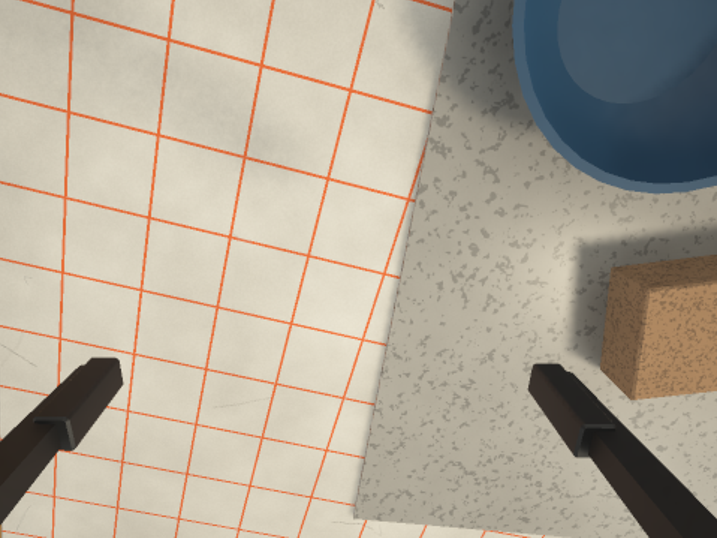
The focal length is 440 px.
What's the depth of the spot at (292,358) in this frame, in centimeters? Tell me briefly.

Maybe 19 centimetres.

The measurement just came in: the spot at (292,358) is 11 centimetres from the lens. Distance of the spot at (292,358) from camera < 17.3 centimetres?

yes

